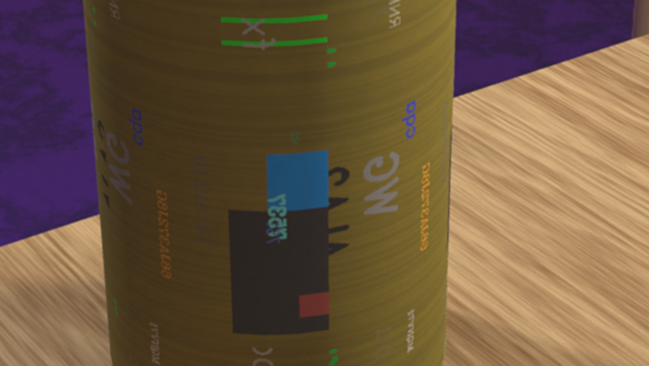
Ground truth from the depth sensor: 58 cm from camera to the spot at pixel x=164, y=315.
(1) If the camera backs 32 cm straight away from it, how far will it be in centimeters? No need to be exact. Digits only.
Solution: 90
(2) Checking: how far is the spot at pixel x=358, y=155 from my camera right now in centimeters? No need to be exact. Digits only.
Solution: 55
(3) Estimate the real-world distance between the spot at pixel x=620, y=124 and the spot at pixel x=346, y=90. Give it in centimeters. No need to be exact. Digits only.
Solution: 29
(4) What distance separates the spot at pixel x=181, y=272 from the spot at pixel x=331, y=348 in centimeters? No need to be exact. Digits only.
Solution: 5
